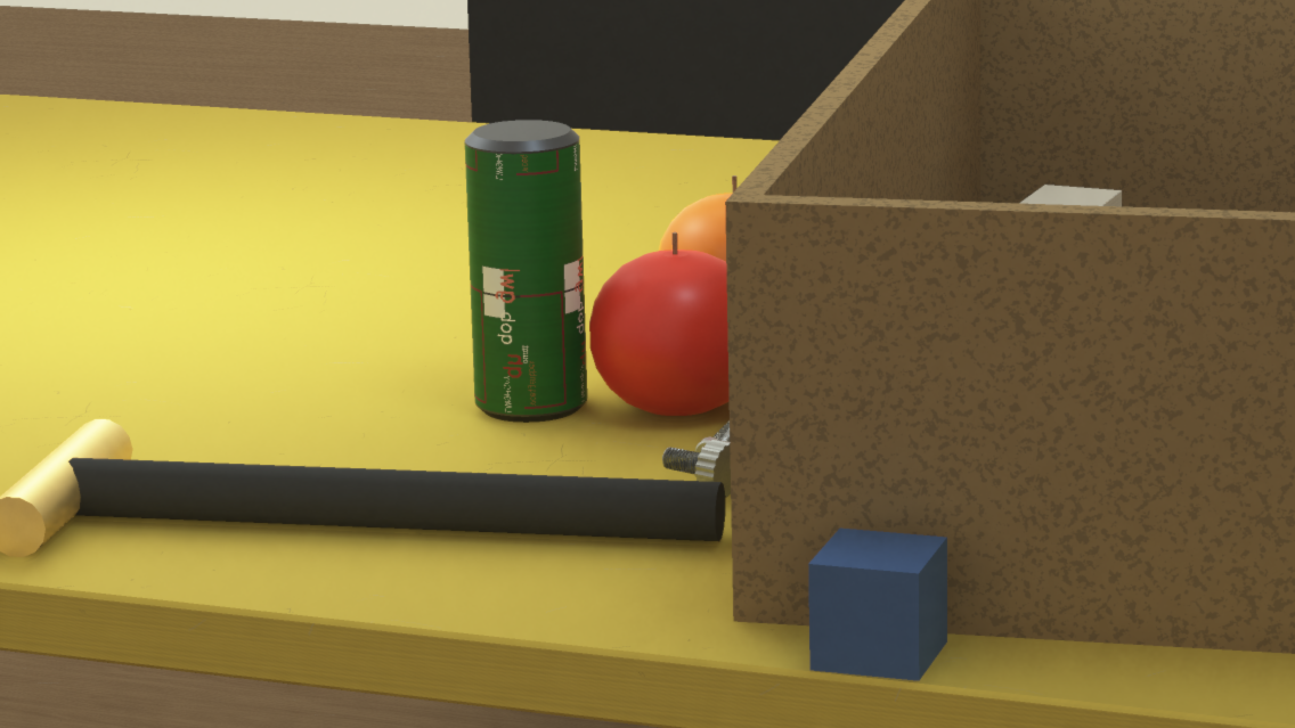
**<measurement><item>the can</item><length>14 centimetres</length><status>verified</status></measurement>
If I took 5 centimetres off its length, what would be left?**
9 centimetres

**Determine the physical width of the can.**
5 centimetres

